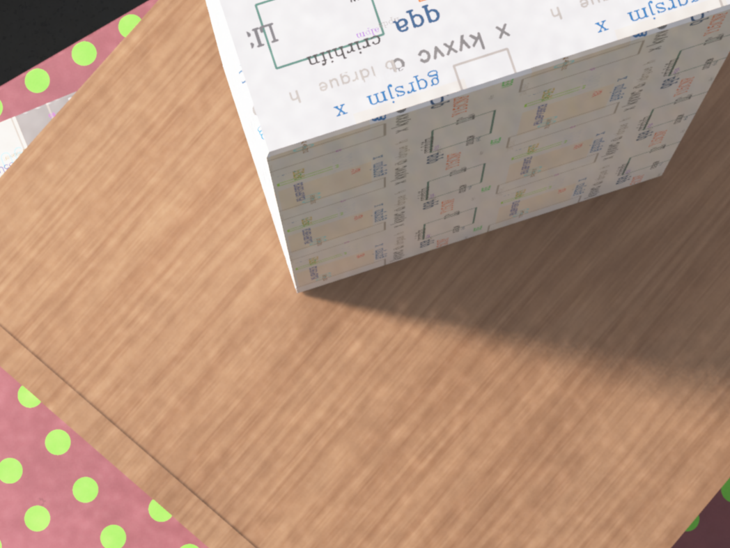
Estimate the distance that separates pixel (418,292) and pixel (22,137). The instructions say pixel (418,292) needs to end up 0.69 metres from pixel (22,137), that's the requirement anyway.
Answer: 0.543 metres.
